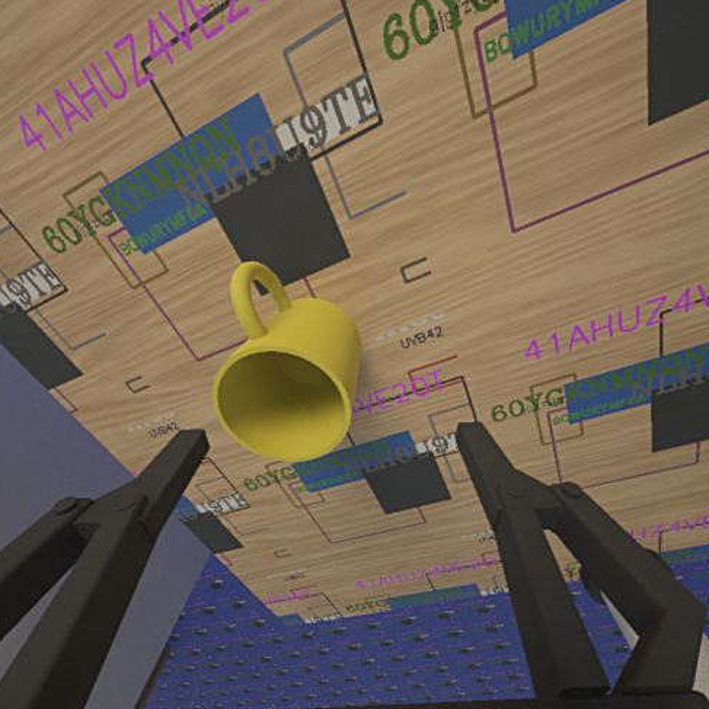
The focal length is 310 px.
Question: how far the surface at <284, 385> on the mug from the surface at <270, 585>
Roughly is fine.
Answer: Close to 34 centimeters.

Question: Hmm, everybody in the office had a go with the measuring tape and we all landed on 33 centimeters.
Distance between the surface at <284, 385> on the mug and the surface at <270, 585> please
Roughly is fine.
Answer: No need to estimate: it's 33 centimeters.

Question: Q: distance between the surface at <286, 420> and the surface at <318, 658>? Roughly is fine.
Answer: Straight line: 237 centimeters.

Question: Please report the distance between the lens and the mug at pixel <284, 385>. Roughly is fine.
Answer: 25 centimeters from the camera.

